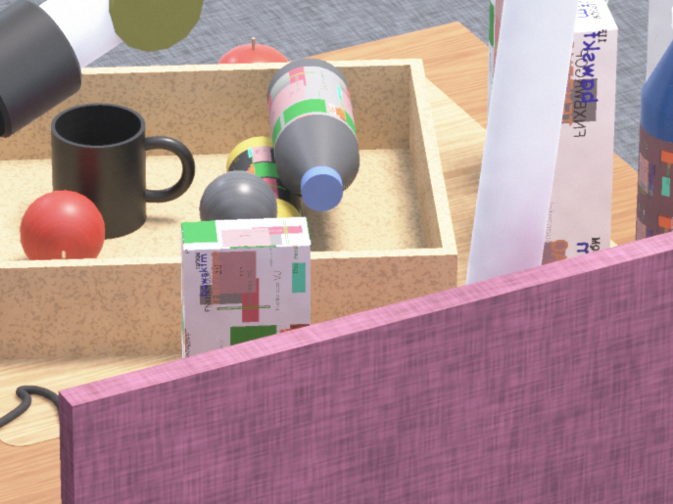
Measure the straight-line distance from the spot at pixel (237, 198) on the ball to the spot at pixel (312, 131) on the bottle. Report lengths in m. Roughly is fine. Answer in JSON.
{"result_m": 0.1}
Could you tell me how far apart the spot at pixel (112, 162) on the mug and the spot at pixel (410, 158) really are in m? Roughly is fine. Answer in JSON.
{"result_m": 0.3}
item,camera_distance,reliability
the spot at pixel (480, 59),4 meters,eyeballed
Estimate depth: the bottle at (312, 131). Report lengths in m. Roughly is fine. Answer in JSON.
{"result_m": 3.8}
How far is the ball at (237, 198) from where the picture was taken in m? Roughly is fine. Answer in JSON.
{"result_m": 3.7}
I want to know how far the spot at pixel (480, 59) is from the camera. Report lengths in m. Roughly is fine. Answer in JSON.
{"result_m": 4.1}
